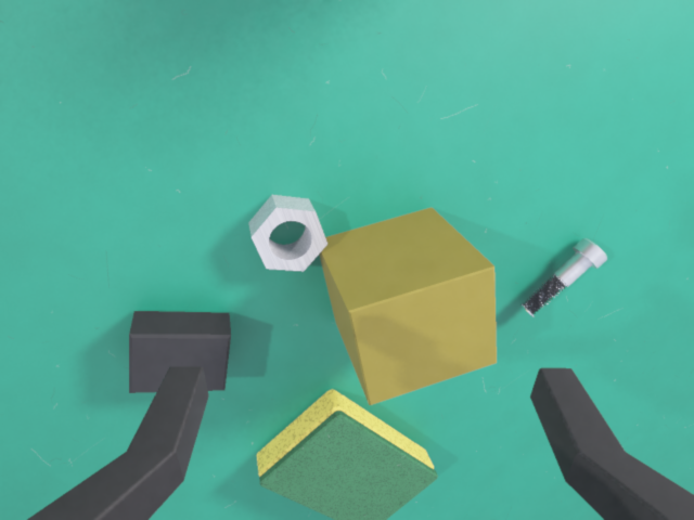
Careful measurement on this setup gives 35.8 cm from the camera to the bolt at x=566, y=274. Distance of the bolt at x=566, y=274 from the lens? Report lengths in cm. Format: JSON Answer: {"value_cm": 35.8}
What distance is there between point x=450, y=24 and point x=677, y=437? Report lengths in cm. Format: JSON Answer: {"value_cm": 52.8}
